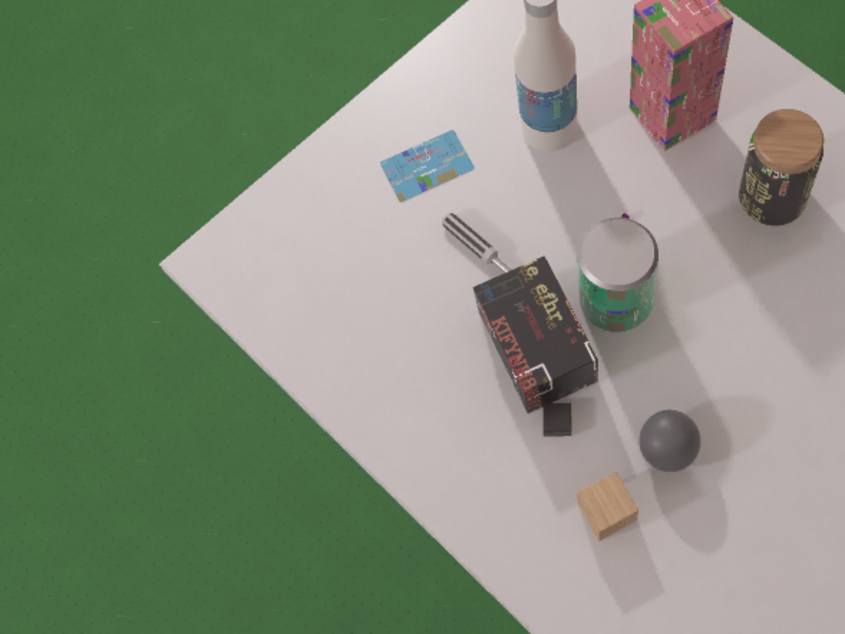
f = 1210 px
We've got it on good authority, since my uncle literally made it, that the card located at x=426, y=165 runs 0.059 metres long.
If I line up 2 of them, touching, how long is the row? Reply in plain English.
Going by the figure you gave, it's 0.118 metres.
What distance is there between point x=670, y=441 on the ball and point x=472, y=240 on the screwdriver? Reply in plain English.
It comes to 0.209 metres.
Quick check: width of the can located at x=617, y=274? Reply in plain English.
0.05 metres wide.
